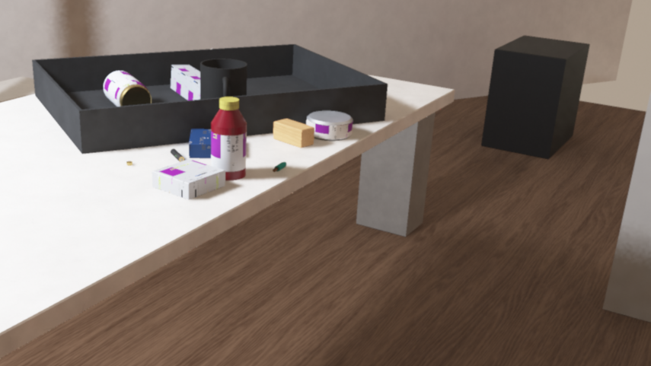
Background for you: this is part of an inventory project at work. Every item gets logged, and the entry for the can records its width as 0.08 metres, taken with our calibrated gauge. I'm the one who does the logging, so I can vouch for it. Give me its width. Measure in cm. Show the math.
True size = 8.0 cm (given)
There's nothing to calculate: the width is 8.0 cm.
